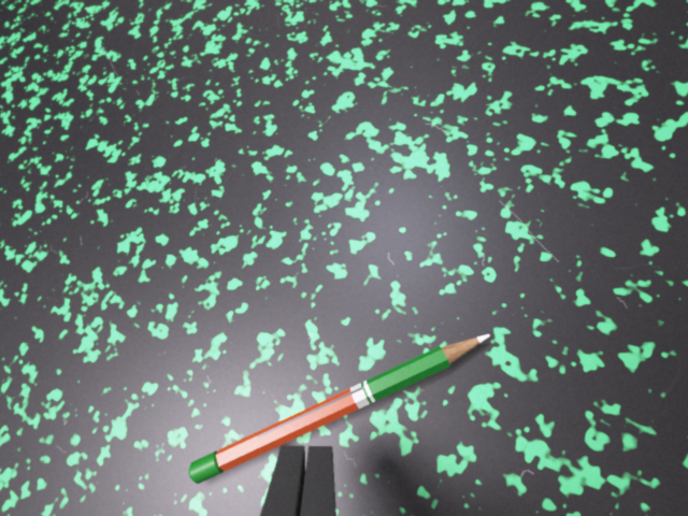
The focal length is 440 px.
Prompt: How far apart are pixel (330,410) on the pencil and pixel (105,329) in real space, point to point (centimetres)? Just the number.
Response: 10.6

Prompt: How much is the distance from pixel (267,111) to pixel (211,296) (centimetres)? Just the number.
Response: 9.5

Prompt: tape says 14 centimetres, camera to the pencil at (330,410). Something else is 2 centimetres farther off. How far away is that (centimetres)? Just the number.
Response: 16

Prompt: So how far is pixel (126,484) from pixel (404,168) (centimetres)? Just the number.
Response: 15.4

